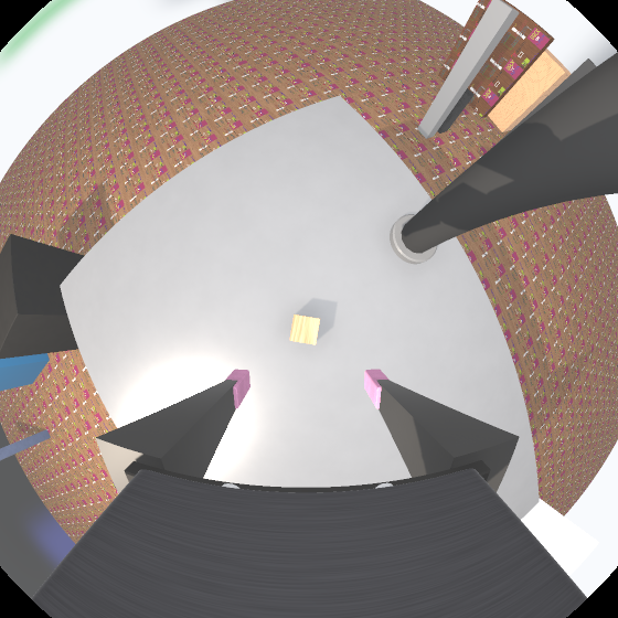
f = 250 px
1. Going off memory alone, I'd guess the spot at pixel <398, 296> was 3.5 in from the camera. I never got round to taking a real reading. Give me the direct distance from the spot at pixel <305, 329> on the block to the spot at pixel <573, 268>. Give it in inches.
105.2 in.
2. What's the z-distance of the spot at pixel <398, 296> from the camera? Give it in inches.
16.3 in.
